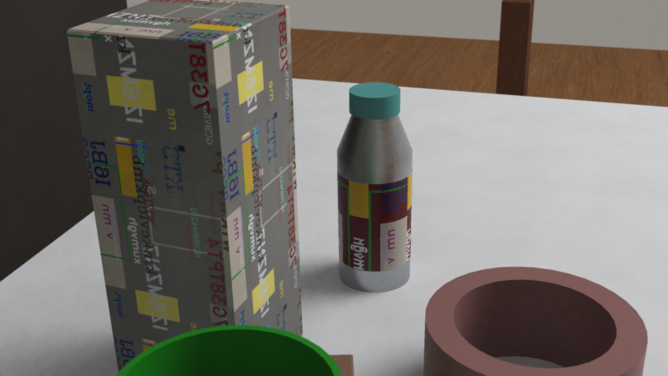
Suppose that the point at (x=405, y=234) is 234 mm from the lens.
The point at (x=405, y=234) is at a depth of 234 mm.
